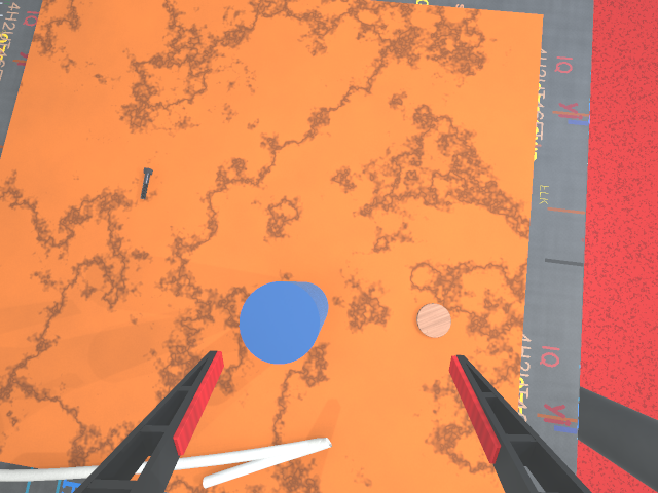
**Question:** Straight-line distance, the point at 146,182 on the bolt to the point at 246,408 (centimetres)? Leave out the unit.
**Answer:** 14.5

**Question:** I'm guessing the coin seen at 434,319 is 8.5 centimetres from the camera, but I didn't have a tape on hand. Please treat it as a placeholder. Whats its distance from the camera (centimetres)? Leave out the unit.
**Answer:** 16.9

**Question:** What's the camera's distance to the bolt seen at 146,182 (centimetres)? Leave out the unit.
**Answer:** 18.5

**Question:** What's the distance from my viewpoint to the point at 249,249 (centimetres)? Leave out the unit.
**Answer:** 18.1

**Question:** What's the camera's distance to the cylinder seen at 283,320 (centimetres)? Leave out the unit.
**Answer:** 10.8

